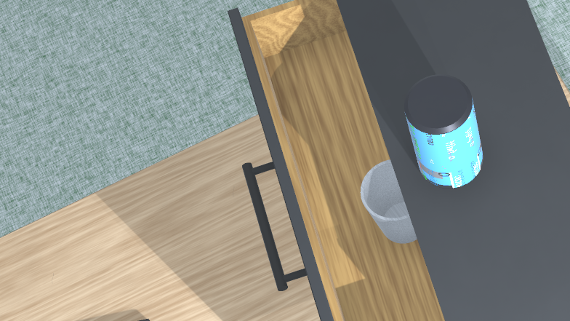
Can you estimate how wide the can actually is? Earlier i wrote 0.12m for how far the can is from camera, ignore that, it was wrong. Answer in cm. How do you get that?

Distance ≈ 173.4 cm
Edges: (411, 139), (476, 123)
Span in the image = √((476 - 411)² + (139 - 123)²) = 67 px
Focal length ≈ 1800 px
Actual span = distance · span in the image / focal length = 173.4 · 67 / 1800 = 6.5 cm
